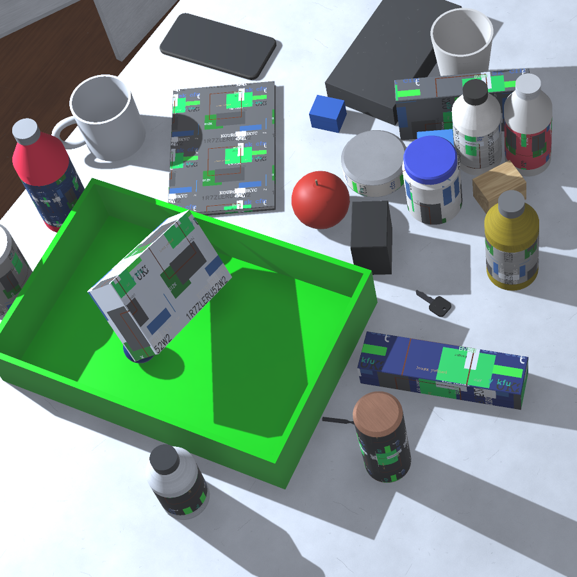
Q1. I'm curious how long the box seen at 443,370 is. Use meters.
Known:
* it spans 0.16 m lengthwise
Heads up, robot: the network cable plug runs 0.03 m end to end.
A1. 0.16 m.

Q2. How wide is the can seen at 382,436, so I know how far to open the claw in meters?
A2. 0.04 m wide.

